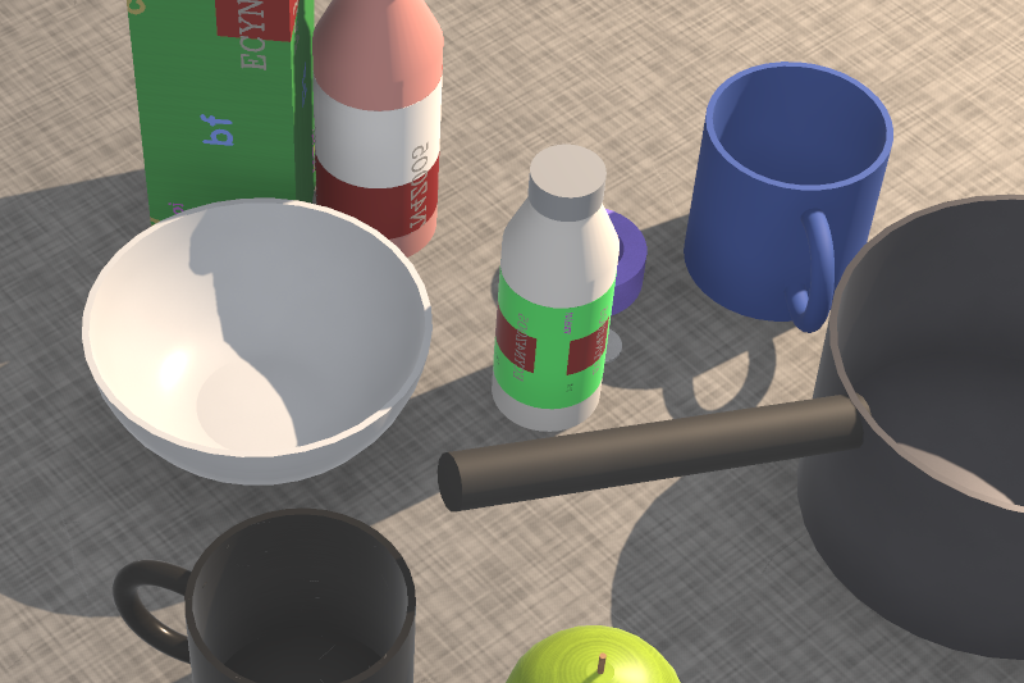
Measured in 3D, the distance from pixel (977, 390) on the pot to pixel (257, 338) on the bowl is 31.7 centimeters.
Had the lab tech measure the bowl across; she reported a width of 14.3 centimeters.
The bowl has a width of 14.3 centimeters.
